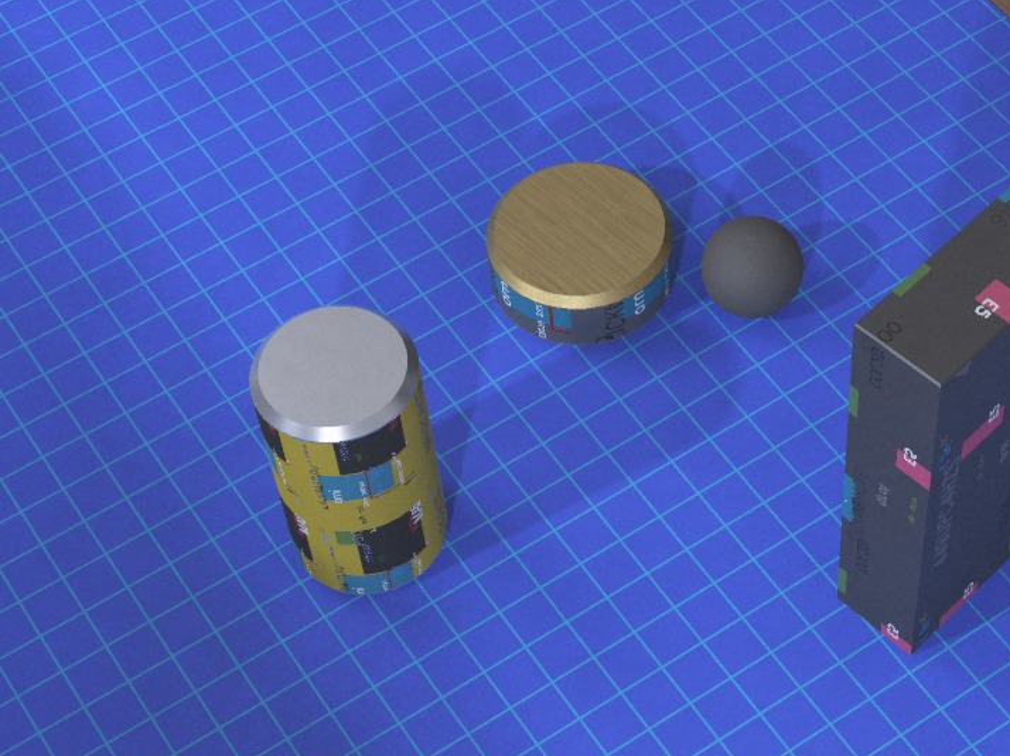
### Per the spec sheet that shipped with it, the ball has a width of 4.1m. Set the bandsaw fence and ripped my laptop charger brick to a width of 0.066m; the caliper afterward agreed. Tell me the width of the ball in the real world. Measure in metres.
About 0.044m, going by the photo. Is 4.1m a typo?

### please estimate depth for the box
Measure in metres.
About 0.88m from the camera.

